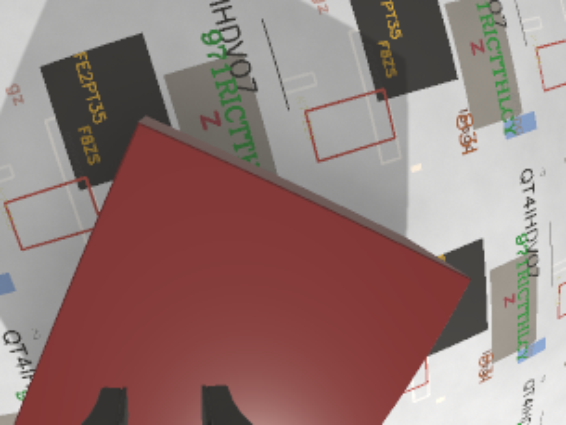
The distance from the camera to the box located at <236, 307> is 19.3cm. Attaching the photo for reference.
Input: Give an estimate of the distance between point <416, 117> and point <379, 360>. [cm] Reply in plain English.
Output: It comes to 13.3cm.
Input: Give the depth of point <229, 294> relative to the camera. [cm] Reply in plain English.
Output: 19.1cm from the camera.
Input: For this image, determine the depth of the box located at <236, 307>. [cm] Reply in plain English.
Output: That's 19.3cm.
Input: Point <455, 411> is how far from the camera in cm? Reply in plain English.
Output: That's 32.8cm.
